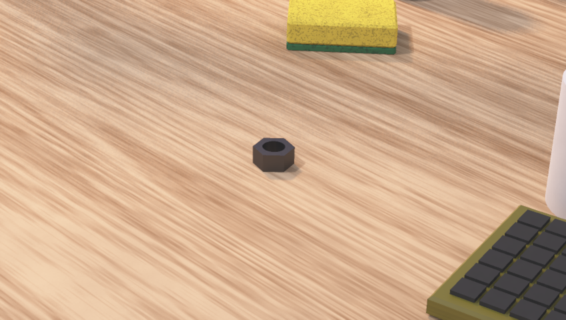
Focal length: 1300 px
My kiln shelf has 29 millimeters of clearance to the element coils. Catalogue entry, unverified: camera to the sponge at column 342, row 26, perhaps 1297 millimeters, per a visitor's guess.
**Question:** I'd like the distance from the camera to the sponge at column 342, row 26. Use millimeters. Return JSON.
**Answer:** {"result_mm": 1073}

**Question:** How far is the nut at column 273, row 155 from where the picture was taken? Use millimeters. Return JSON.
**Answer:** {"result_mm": 899}

